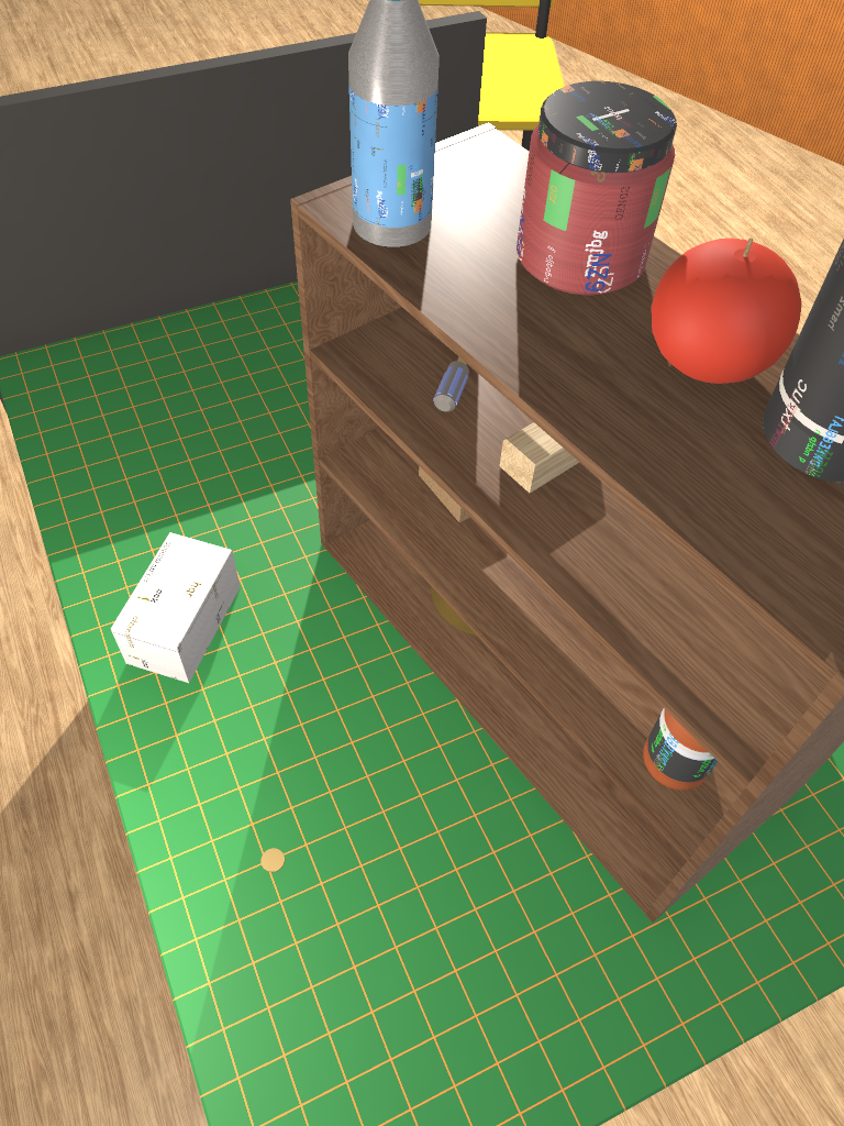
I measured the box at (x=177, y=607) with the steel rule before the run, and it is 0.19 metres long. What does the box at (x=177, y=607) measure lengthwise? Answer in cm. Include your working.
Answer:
Physical span ≈ 19.0 cm (from the question)
There's nothing to calculate: the length is 19.0 cm.
